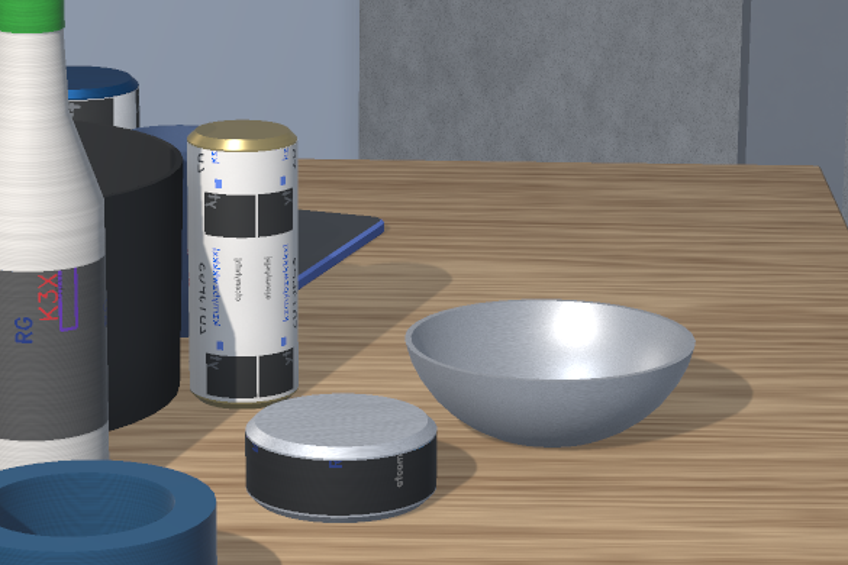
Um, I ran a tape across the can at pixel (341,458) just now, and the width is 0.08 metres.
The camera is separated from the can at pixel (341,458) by 1.28 metres.
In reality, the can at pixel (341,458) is 0.08 metres wide.
